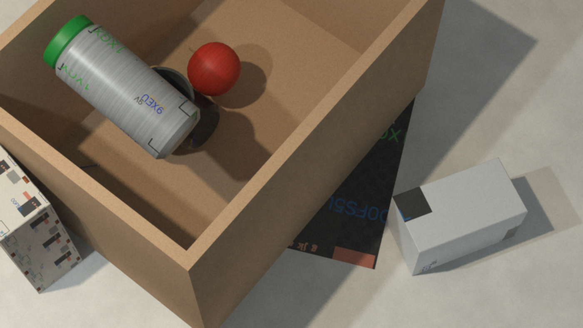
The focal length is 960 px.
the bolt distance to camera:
110 cm
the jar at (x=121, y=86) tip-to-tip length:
15.5 cm
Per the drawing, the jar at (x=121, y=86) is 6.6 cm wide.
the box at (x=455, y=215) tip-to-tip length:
14.5 cm
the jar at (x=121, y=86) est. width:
6.6 cm
